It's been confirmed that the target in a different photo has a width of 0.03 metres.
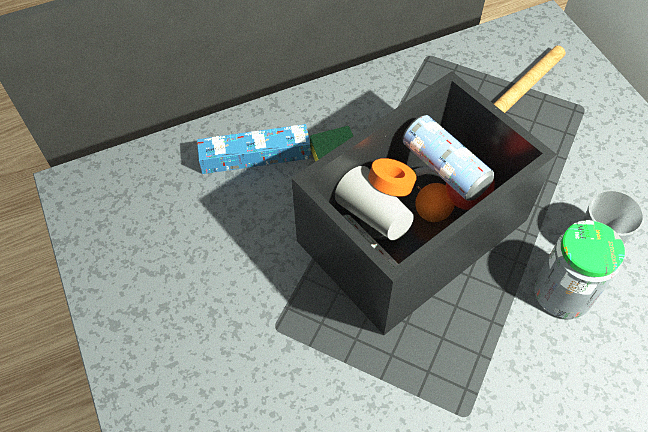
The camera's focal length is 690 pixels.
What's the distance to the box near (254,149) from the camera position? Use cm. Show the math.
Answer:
Real span ≈ 5.6 cm
Endpoints: (251, 131), (256, 166)
Span in pixels = √((256 - 251)² + (166 - 131)²) = 35 px
Depth = focal length × real span / span in pixels = 690 × 5.6 / 35 = 110.4 cm
